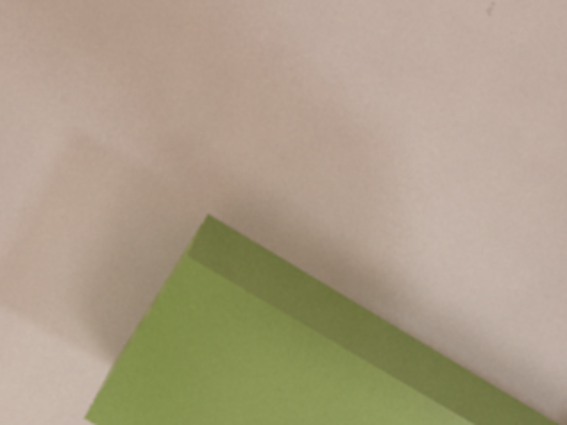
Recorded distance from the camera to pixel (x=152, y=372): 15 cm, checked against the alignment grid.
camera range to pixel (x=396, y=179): 15.3 cm
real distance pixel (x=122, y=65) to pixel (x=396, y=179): 4.3 cm
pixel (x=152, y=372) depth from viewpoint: 15 cm
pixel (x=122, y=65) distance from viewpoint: 15.1 cm
